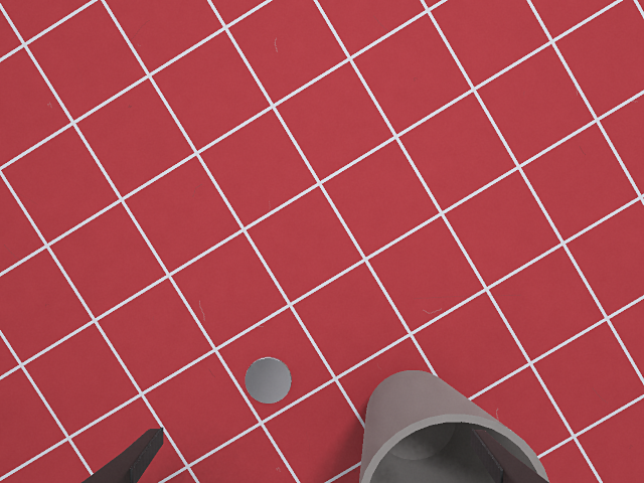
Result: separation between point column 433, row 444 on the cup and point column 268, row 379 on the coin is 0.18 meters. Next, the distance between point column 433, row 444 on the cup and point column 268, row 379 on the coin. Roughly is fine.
0.18 meters.

